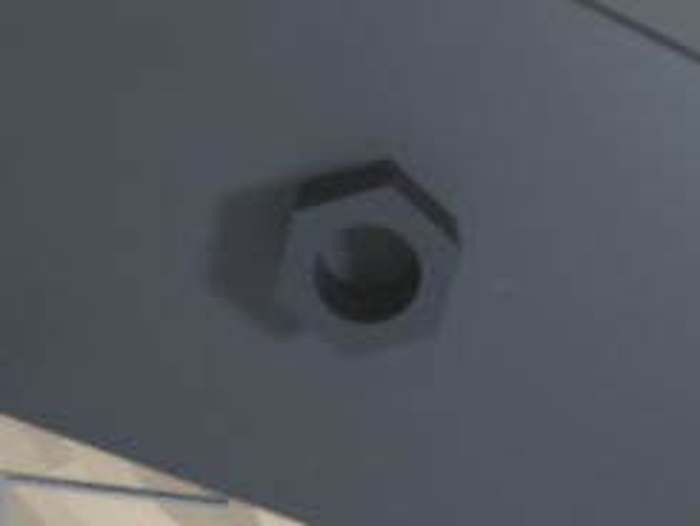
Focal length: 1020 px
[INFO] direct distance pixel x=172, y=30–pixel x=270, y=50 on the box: 22 mm
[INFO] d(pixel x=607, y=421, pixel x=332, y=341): 82 mm
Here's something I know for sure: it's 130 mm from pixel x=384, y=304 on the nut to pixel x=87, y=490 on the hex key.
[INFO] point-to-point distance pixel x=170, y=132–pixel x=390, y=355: 79 mm
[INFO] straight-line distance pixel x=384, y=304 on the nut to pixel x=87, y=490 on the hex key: 130 mm
